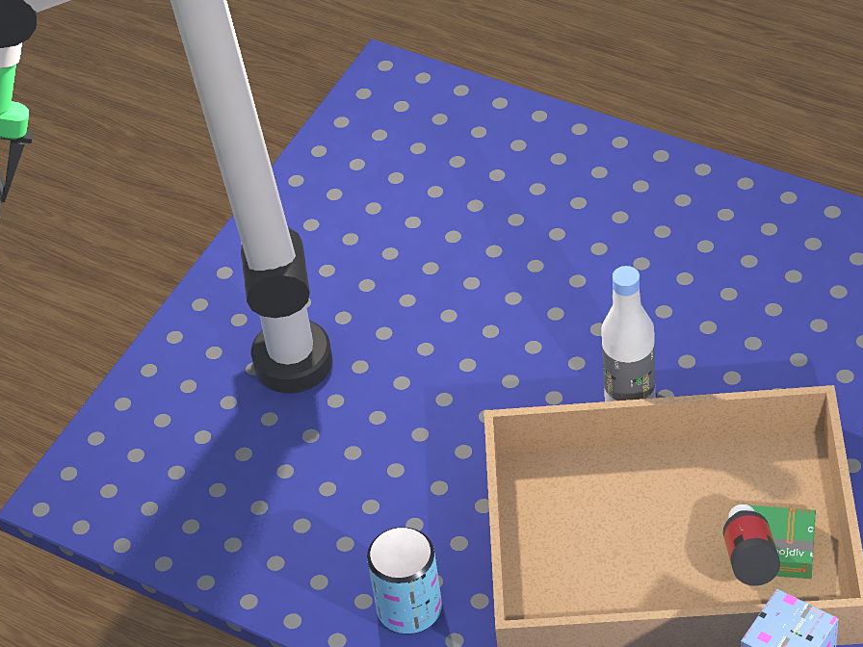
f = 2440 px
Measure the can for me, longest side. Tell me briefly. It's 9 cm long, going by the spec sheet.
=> The overall length of the can works out to 9 cm.
